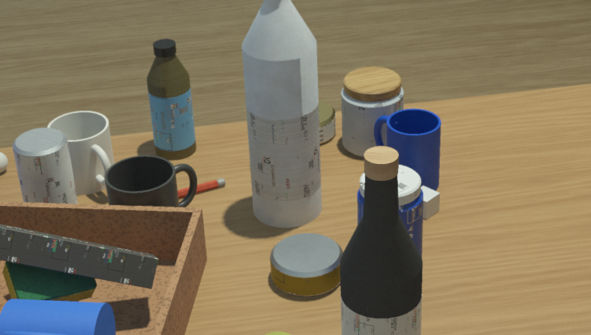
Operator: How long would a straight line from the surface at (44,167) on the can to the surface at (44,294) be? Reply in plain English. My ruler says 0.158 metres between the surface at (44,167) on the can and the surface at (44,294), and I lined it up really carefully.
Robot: The stated value is 0.158 metres.
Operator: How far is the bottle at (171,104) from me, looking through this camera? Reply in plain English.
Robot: 1.205 metres.
